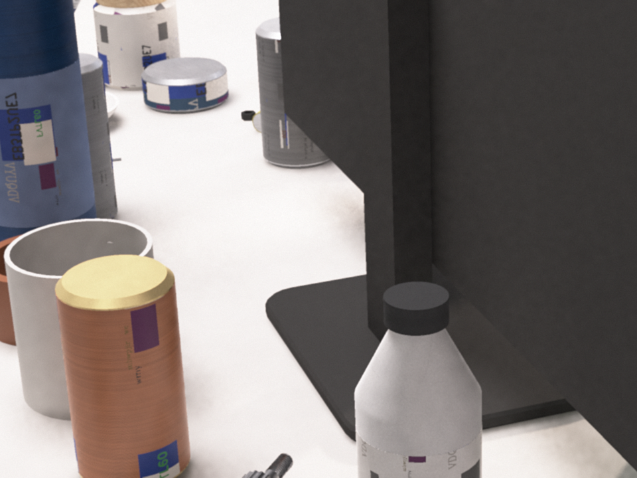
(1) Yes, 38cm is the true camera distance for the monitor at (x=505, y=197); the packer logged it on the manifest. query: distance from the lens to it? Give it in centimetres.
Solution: Relative to the camera, the monitor at (x=505, y=197) sits at a depth of 38cm.
